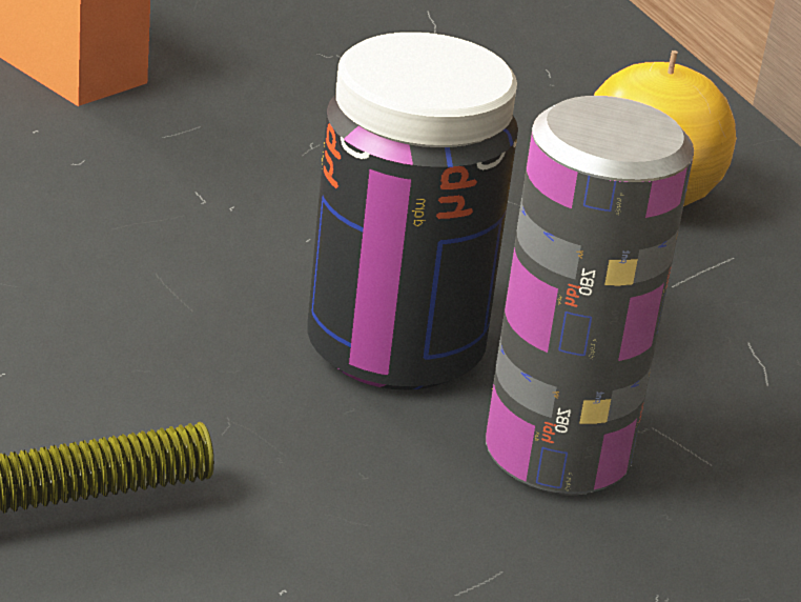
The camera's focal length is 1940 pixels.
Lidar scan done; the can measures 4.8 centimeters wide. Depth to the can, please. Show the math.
Real size = 4.8 cm (your figure)
Opposite edges: (509, 280), (662, 310)
Size in the image = sqrt((662 - 509)**2 + (310 - 280)**2) = 156 px
Depth = focal length * real size / size in the image = 1940 * 4.8 / 156 = 59.7 cm
